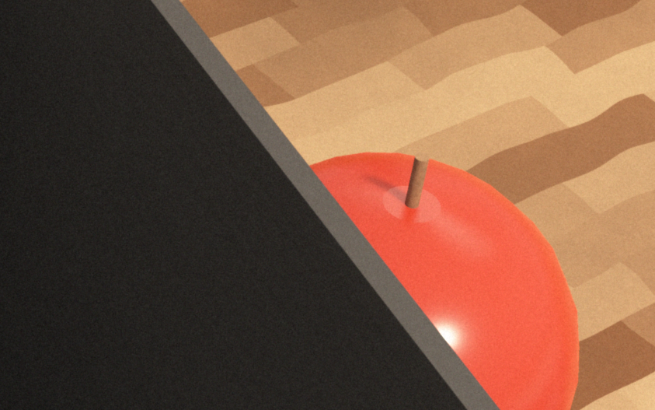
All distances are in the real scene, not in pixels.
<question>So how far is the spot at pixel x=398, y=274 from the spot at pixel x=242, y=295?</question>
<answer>Approx. 0.064 meters</answer>
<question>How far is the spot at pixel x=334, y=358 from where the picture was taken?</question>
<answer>Approx. 0.382 meters</answer>
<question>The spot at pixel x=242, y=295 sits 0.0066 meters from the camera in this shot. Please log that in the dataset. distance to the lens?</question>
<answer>Roughly 0.404 meters. The 0.0066 meters figure must have the wrong number or unit.</answer>
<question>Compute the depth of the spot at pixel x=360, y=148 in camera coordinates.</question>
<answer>Approx. 0.598 meters</answer>
